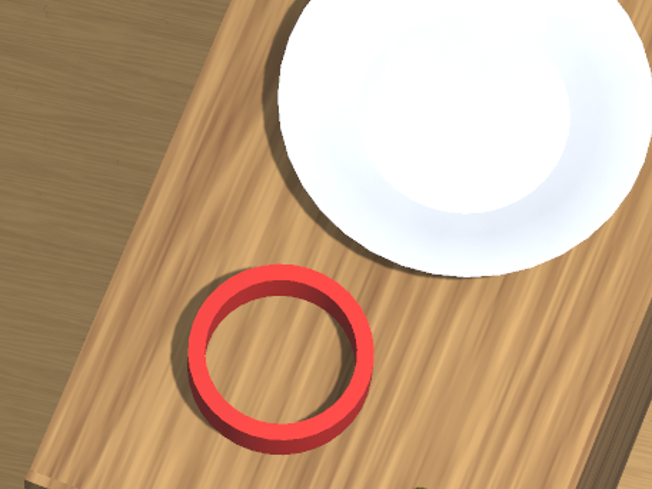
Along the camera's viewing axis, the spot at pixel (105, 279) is 3.66 m out.
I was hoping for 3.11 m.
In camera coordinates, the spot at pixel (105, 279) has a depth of 3.66 m.
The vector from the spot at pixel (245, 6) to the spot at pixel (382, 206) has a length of 0.13 m.
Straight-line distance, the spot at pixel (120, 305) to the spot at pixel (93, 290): 0.55 m.
